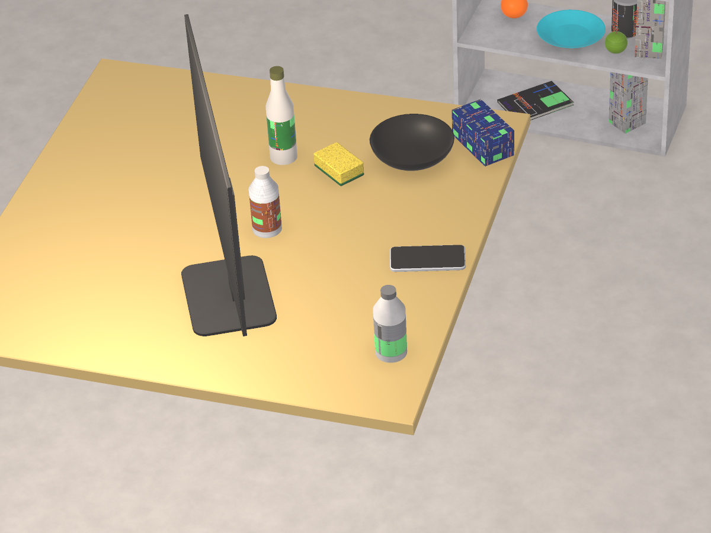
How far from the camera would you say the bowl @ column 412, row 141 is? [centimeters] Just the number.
483
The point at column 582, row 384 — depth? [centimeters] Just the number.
518
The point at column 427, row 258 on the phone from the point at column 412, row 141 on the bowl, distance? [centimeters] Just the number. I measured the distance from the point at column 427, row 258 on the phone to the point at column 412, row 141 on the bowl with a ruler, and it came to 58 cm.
58
